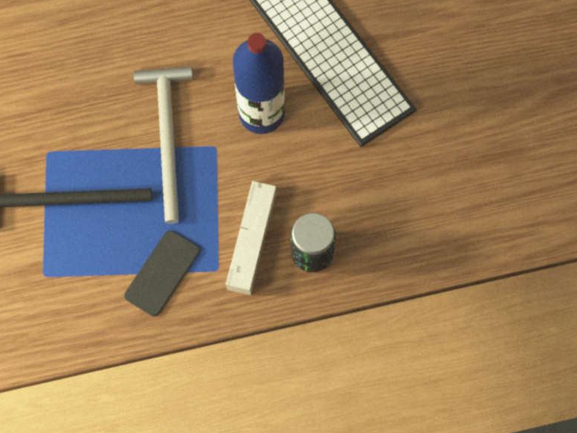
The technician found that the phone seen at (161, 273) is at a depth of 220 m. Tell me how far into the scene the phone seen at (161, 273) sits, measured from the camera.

Roughly 220 cm. The 220 m figure must have the wrong number or unit.

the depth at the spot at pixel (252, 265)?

217 cm

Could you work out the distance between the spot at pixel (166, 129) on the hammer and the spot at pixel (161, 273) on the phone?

27 cm

